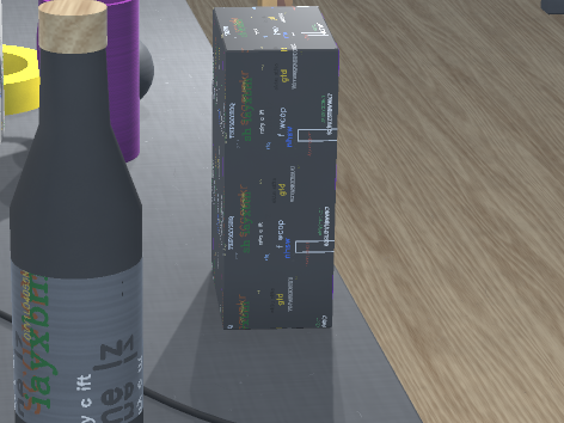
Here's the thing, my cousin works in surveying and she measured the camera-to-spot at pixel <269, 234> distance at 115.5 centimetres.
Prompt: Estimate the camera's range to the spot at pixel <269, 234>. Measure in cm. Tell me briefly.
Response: The distance from the camera to the spot at pixel <269, 234> is 115.5 centimetres.

